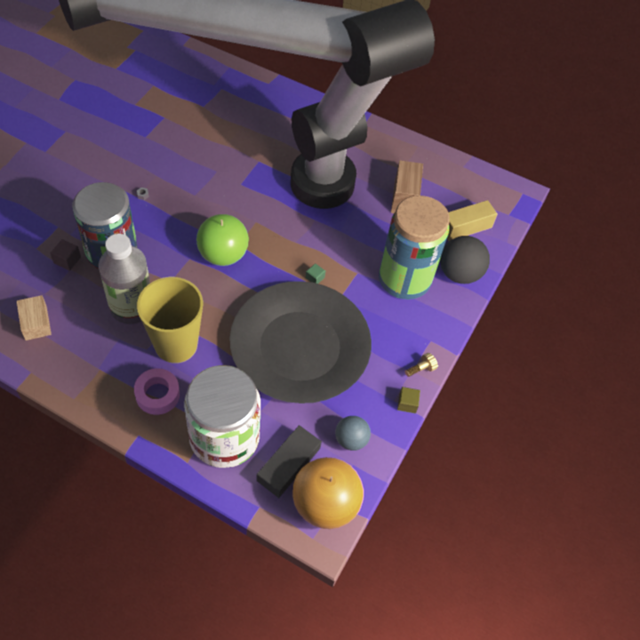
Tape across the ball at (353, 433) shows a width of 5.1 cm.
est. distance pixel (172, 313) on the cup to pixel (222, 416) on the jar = 27.5 cm
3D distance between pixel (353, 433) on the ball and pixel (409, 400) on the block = 11.9 cm
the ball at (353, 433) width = 5.1 cm
